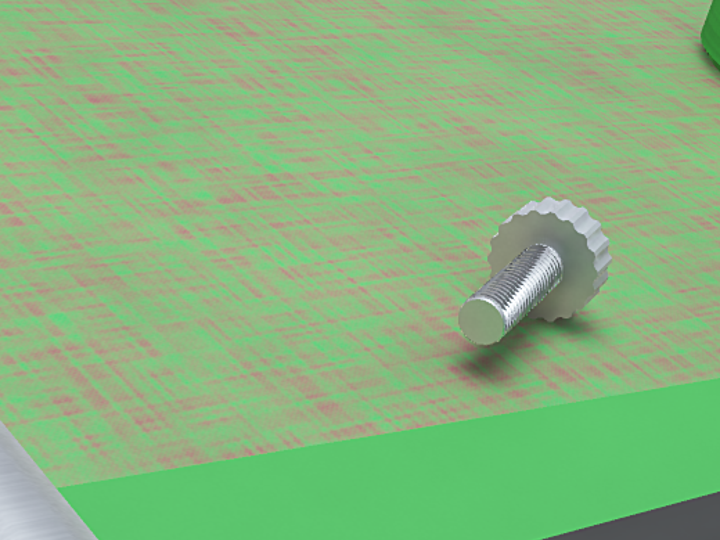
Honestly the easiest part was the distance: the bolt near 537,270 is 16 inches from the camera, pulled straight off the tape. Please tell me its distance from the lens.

16 inches.

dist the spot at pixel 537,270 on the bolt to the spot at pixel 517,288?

0.5 inches.

